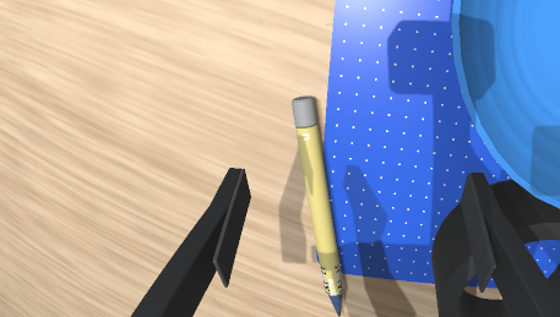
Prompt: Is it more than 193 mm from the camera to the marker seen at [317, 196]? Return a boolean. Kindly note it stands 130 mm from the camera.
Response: False

